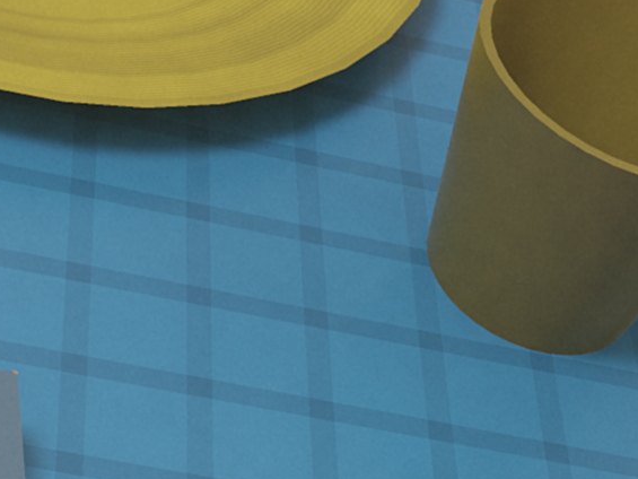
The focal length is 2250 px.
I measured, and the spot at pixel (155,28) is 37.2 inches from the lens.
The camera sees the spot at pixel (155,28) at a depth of 37.2 inches.
